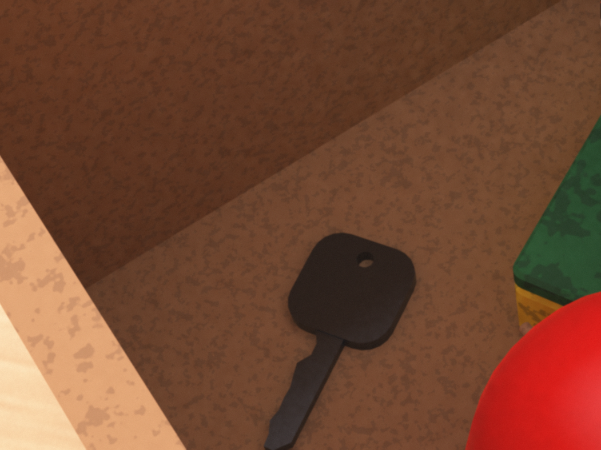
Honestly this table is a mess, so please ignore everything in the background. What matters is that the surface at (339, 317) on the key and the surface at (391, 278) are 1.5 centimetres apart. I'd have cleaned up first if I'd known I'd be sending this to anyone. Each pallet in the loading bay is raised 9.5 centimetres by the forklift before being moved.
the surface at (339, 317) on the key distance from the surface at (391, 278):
1.5 centimetres
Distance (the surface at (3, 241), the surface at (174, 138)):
17.9 centimetres
